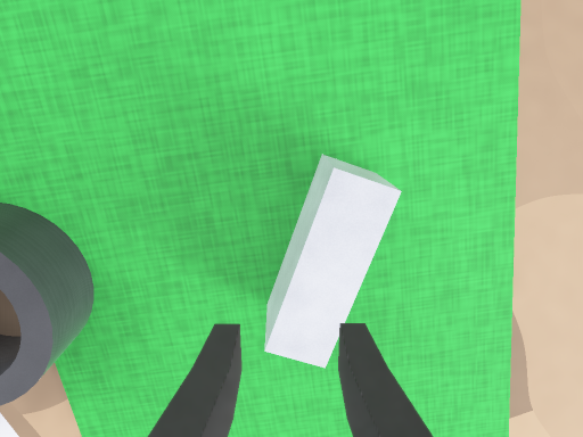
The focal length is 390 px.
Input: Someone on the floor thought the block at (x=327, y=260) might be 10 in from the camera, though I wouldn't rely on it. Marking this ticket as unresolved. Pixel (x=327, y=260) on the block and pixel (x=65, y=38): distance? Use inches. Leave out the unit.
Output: 7.2
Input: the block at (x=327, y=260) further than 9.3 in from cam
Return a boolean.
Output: false
